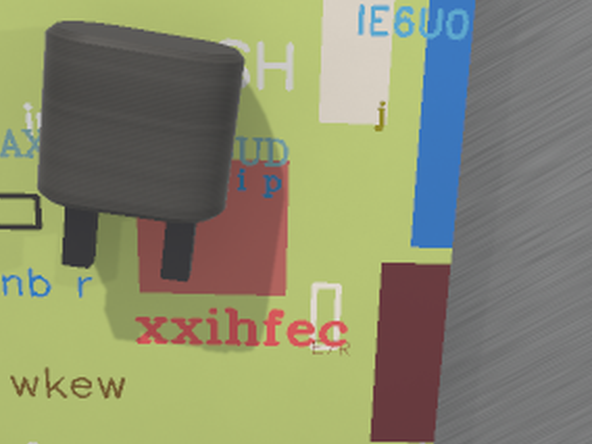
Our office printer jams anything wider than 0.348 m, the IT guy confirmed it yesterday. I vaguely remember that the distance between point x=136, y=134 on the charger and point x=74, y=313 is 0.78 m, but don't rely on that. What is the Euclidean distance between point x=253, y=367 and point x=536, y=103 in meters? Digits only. 0.104
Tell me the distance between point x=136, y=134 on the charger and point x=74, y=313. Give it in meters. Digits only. 0.062
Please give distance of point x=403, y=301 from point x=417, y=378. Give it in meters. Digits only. 0.023
